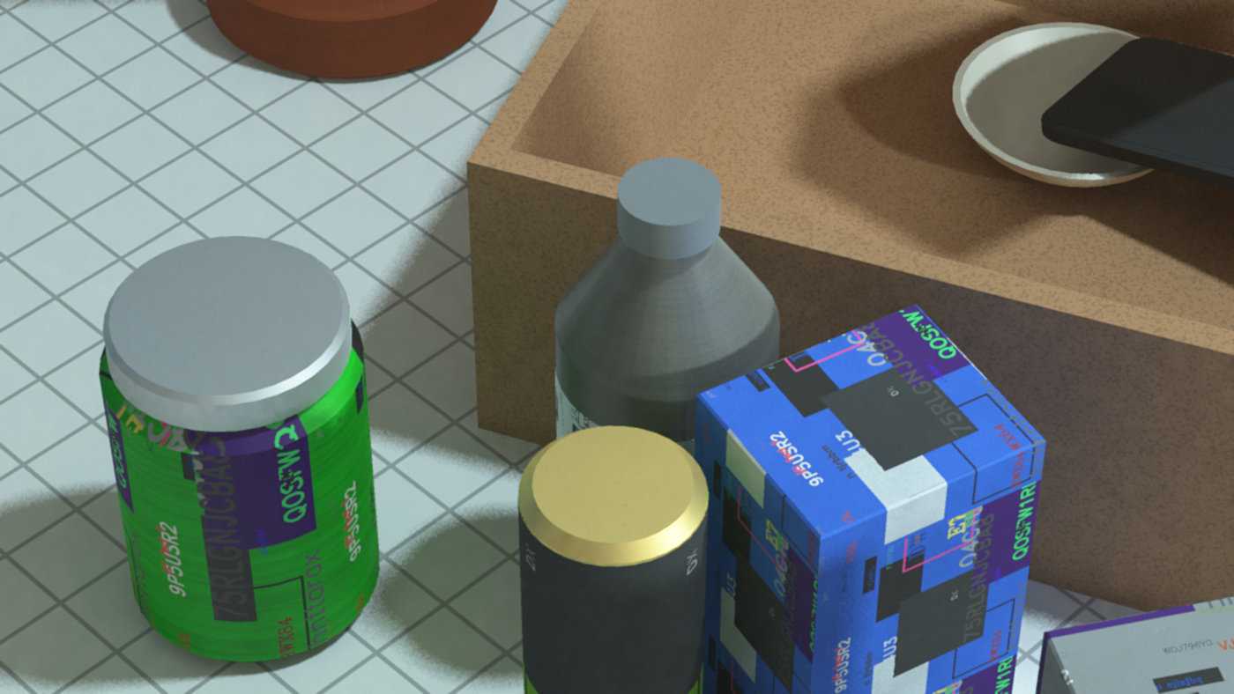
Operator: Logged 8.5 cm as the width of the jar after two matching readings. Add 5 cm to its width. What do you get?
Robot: 13.5 cm
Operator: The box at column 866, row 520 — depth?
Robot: 93.7 cm
